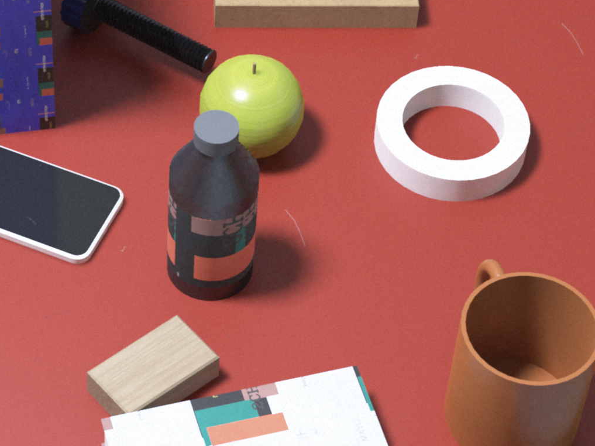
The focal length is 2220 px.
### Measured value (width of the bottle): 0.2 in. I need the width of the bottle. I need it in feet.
That 0.2 in doesn't fit this picture. I'd estimate 0.2 feet.

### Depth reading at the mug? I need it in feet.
Somewhere near 5 feet.

